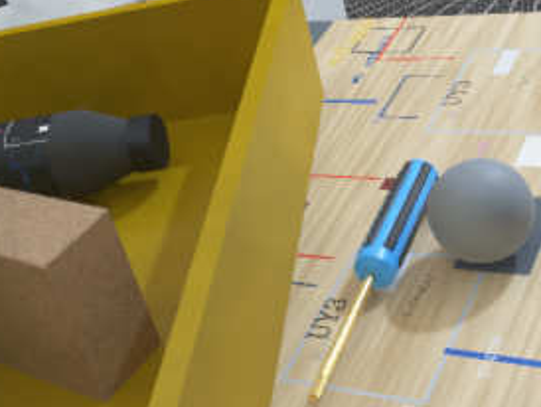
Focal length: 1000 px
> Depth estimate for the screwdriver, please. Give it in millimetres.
about 416 mm
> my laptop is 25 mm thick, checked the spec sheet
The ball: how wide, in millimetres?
about 41 mm
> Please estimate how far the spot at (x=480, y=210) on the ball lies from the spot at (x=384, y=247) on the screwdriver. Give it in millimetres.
about 44 mm
